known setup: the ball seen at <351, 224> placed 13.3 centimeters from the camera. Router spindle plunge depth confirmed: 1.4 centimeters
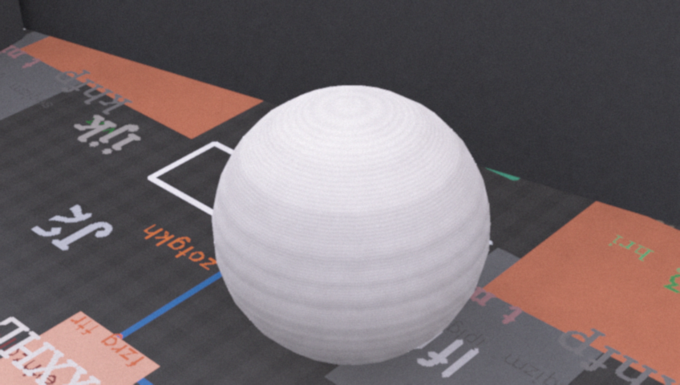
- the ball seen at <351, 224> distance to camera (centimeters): 13.3
